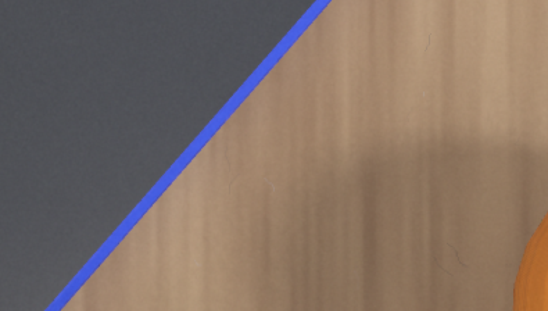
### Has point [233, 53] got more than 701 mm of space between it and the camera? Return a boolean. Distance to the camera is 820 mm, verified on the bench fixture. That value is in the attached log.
True

